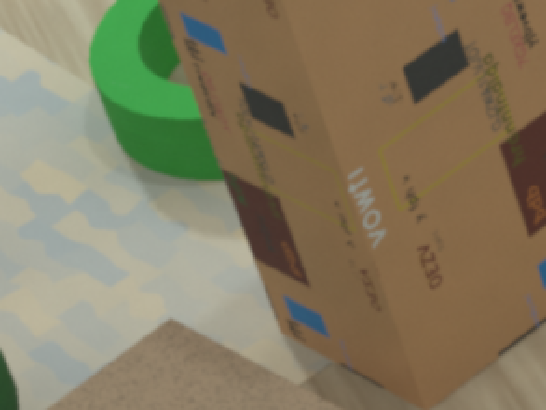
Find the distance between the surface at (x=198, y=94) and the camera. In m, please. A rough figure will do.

Approximately 1.3 m.

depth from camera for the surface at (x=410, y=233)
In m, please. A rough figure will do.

Approximately 1.3 m.

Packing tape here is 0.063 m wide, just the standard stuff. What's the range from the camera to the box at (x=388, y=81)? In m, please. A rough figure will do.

Approximately 1.3 m.

